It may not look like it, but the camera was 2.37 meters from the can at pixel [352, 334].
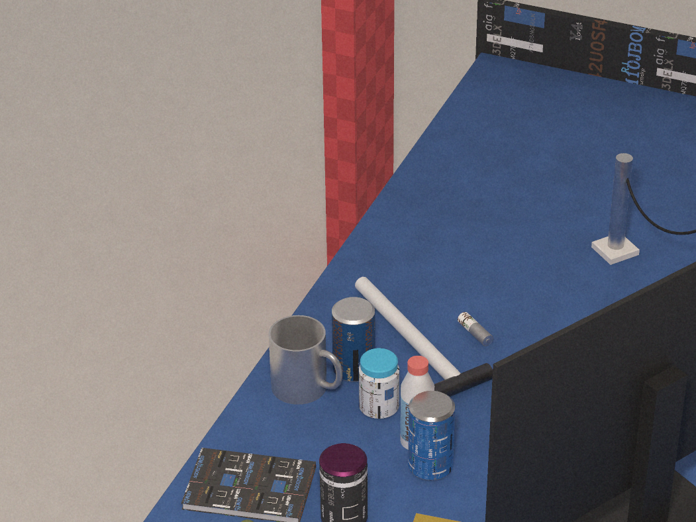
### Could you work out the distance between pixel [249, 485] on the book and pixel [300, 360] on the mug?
approx. 0.19 meters

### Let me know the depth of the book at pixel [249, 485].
approx. 2.25 meters

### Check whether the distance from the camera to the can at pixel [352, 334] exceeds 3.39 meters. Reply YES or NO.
NO

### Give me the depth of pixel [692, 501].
approx. 2.22 meters

